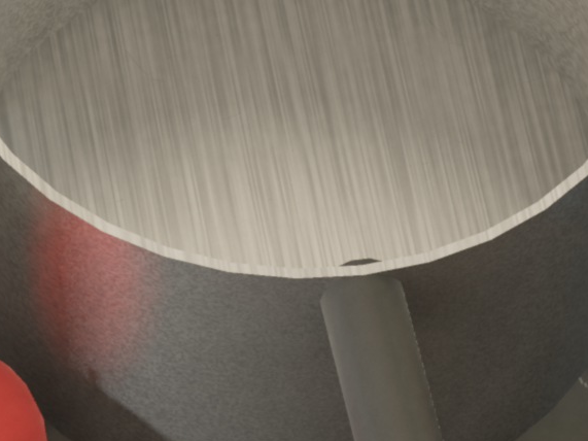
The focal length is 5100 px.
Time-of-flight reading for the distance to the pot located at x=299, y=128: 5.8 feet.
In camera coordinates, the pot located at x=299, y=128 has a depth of 5.8 feet.
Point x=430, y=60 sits 5.9 feet from the camera.
